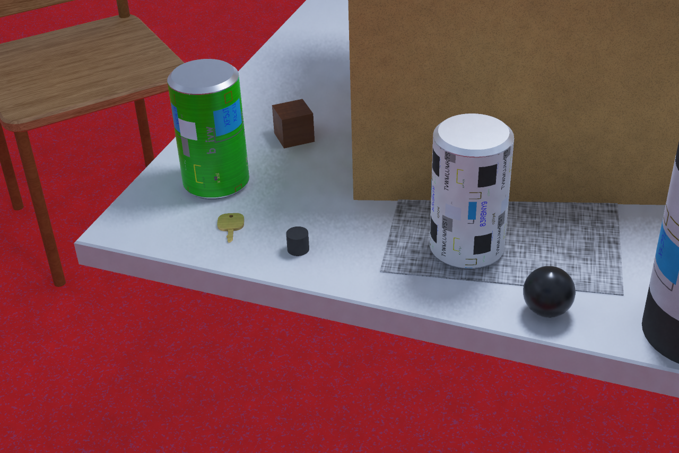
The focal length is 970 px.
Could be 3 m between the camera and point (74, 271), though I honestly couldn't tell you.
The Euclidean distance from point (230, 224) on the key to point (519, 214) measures 0.27 m.
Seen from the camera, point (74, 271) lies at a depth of 2.385 m.
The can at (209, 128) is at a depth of 0.891 m.
